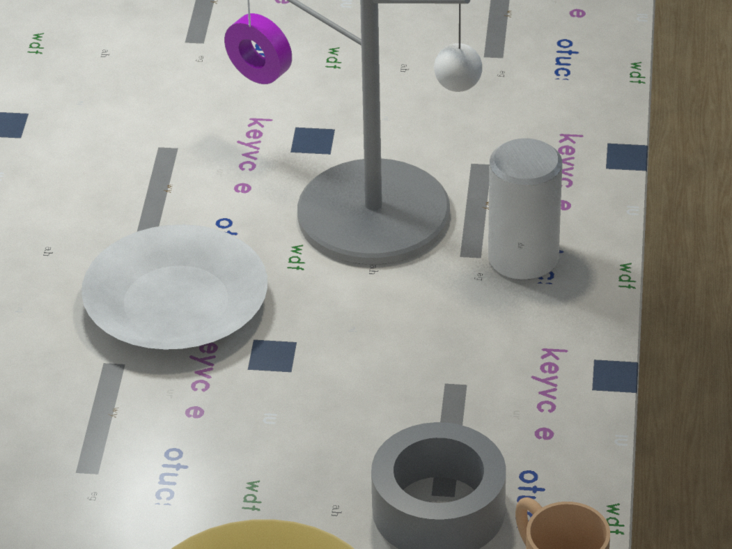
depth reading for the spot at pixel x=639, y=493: 3.6 m
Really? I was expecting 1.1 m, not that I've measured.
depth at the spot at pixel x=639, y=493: 3.6 m
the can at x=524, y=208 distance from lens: 2.5 m
